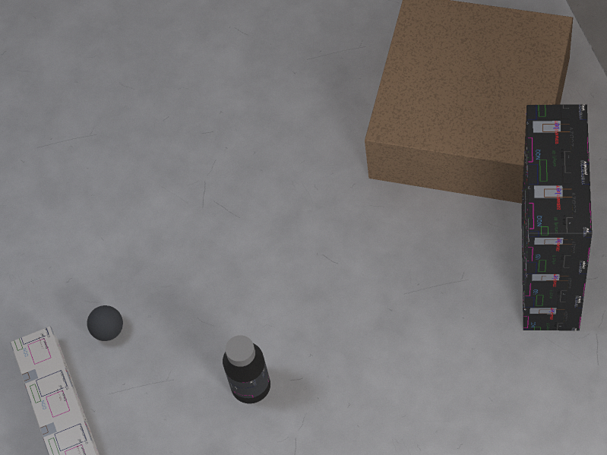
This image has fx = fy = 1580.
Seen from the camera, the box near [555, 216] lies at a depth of 1.55 m.
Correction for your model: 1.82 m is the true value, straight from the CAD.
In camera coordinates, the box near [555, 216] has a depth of 1.82 m.
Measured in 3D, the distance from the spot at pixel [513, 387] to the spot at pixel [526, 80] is 0.41 m.
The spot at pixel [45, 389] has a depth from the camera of 2.01 m.
